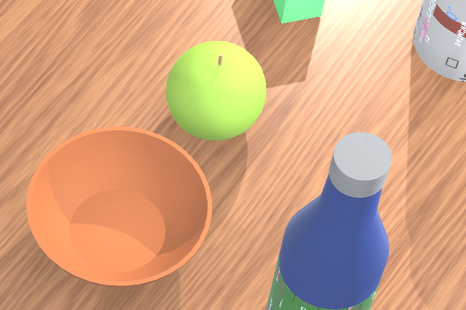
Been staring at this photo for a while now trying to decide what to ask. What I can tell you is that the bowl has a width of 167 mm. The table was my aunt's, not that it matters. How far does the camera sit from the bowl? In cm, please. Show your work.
Physical span = 16.7 cm (from the question)
Edges: (26, 207), (211, 207)
Span in the image = 211 - 26 = 185 px
Focal length: about 1640 px
Distance = focal length * physical span / span in the image = 1640 * 16.7 / 185 = 148.0 cm
